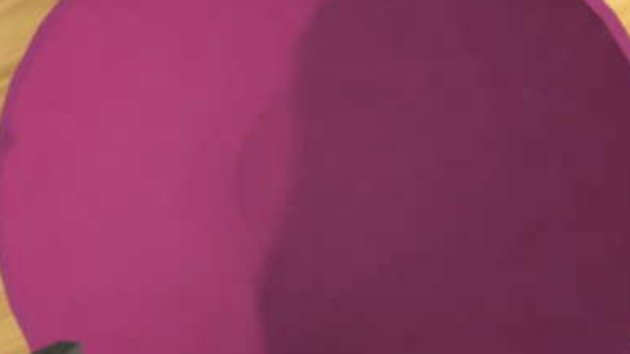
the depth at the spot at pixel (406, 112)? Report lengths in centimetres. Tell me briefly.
Relative to the camera, the spot at pixel (406, 112) sits at a depth of 22.9 cm.
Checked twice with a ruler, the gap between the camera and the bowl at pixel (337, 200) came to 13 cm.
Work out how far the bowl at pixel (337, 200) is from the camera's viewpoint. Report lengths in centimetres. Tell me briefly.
The bowl at pixel (337, 200) has a depth from the camera of 13 cm.
